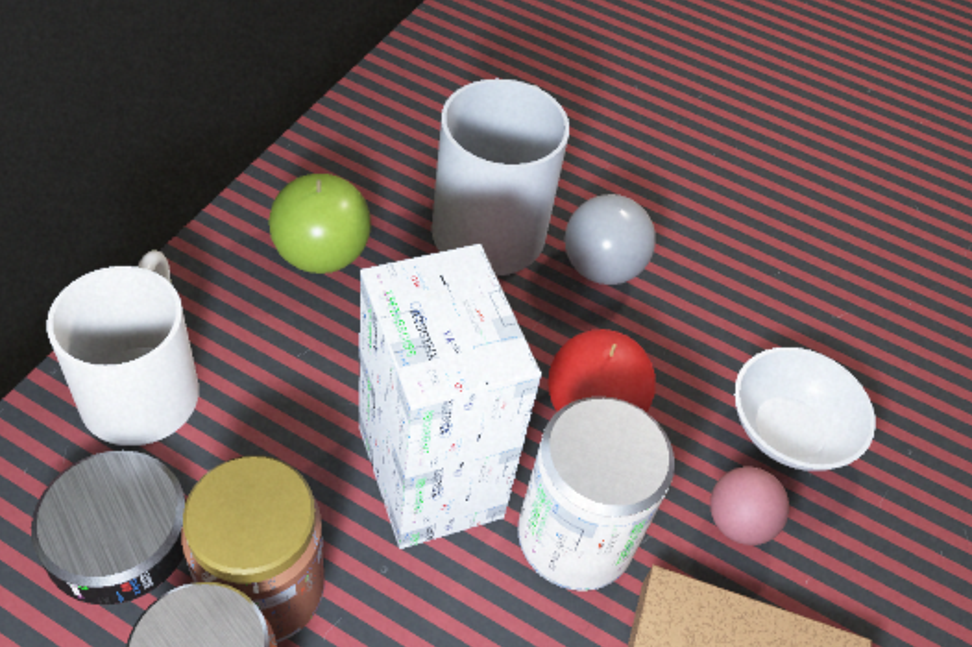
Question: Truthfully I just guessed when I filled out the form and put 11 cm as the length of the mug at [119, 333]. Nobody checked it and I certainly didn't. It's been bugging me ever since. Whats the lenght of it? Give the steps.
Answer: Distance from the camera ≈ 63.9 cm
Opposite edges: (98, 270), (155, 441)
Apparent span = √((155 − 98)² + (441 − 270)²) = 180 px
Focal length ≈ 1020 px
Actual span = distance from the camera × apparent span ÷ focal length = 63.9 × 180 ÷ 1020 = 11.3 cm
